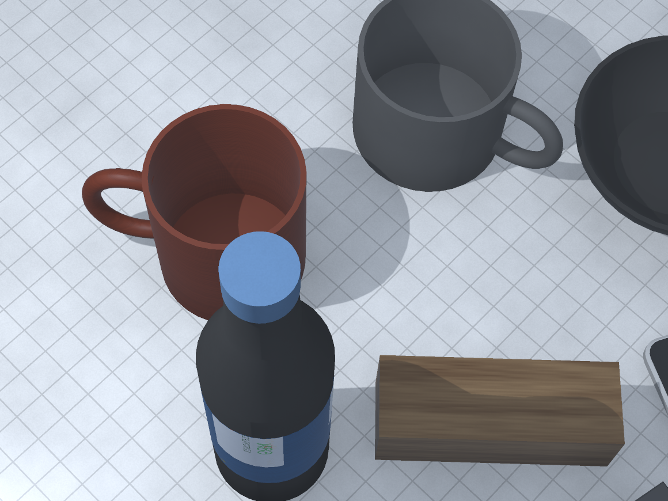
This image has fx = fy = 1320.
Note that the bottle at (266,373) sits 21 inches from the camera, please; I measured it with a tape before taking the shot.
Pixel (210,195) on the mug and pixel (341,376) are 5.1 inches apart.
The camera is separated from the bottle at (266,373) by 21 inches.
